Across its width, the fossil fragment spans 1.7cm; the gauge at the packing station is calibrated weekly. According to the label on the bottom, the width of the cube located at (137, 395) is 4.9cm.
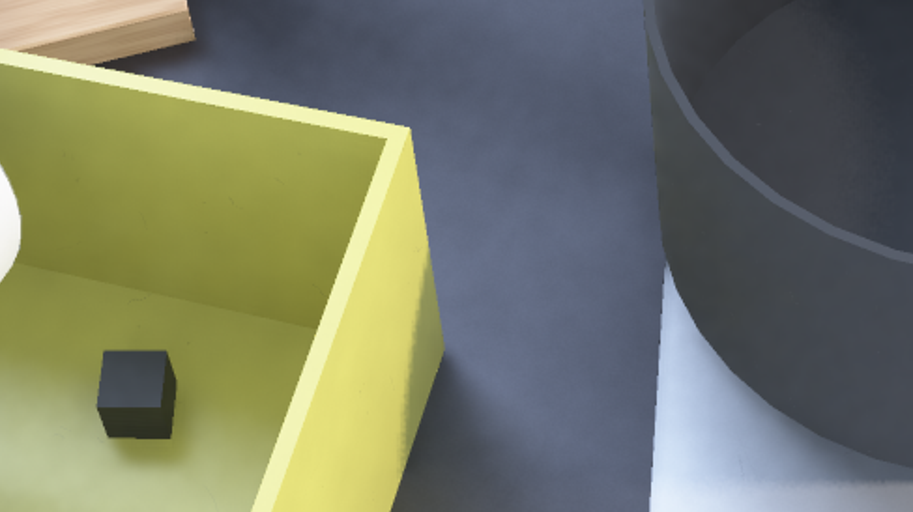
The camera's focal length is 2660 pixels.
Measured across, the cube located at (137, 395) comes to 4.9cm.
